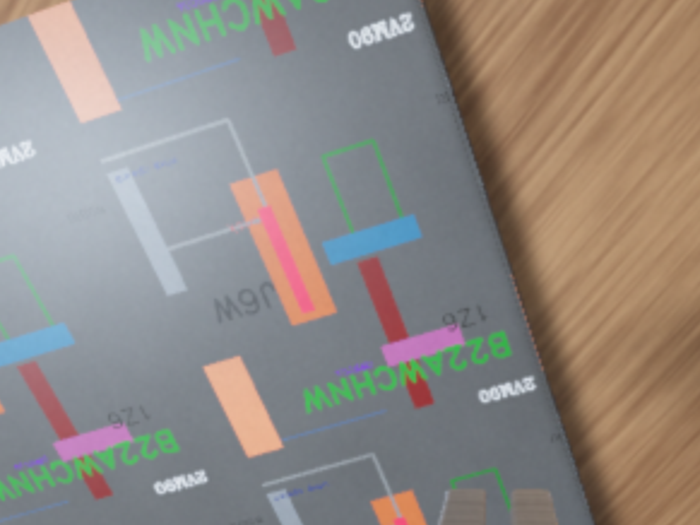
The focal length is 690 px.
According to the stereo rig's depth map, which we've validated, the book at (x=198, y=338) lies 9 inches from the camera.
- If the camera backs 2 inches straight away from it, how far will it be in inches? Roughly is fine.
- 11 inches.
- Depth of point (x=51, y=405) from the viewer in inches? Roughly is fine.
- 10 inches.
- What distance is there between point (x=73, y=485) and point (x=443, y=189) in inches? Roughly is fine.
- 6 inches.
